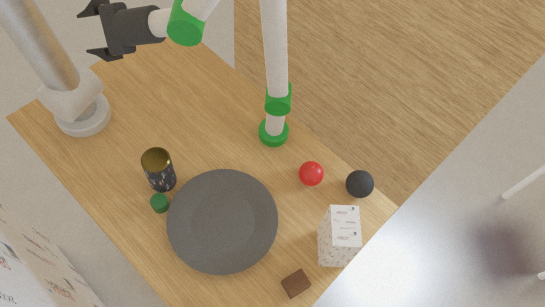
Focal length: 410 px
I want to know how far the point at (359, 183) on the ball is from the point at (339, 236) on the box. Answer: 208 mm
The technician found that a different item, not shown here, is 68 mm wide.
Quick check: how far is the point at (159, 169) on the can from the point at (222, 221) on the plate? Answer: 200 mm
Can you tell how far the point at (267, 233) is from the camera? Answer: 976 mm
